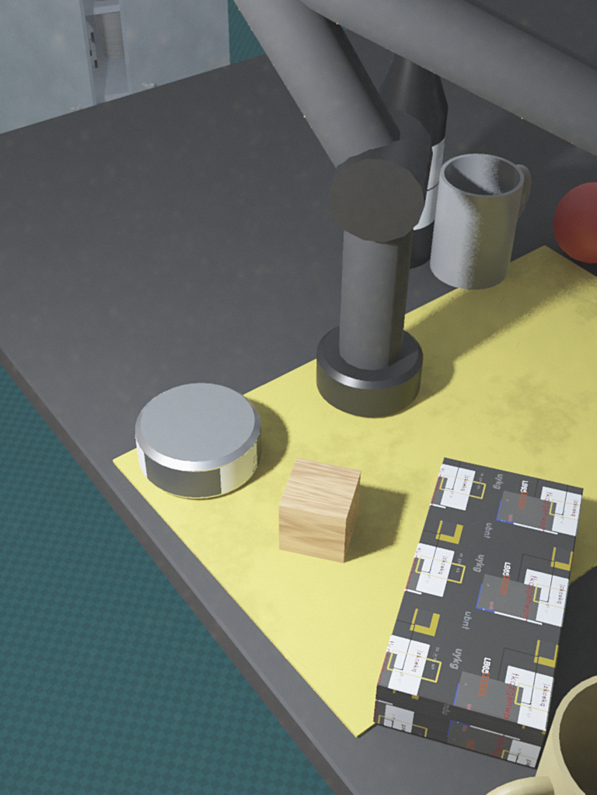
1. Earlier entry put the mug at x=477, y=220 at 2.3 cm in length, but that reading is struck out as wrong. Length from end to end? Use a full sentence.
The true length of the mug at x=477, y=220, not its pixel size, is 11.1 cm.
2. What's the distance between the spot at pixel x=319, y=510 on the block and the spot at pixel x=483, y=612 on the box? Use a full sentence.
A string stretched from the spot at pixel x=319, y=510 on the block to the spot at pixel x=483, y=612 on the box would measure 11.7 cm.
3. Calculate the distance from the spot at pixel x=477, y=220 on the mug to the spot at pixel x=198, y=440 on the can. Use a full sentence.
The distance from the spot at pixel x=477, y=220 on the mug to the spot at pixel x=198, y=440 on the can is 30.2 cm.
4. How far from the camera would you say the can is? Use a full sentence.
The z-distance from the camera to the can is 70.3 cm.
